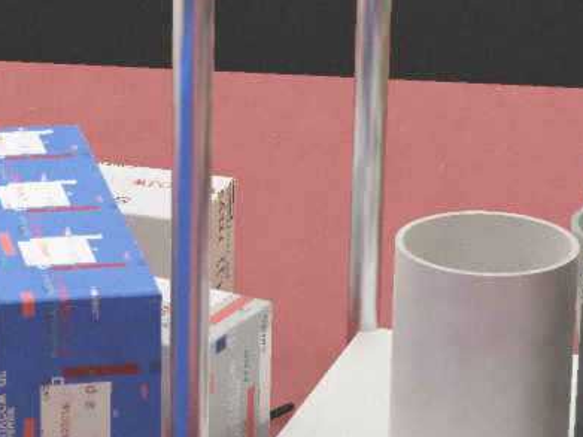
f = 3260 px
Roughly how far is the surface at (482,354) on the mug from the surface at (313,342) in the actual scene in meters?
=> 0.23 metres.
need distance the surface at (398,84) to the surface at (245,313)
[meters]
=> 0.55 metres.
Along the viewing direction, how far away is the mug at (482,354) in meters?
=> 1.33 metres.
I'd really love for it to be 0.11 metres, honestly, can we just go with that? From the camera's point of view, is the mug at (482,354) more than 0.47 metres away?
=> Yes.
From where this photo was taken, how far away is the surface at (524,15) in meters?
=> 4.07 metres.
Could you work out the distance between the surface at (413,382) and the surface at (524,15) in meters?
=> 2.75 metres.
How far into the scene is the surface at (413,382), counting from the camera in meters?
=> 1.35 metres.
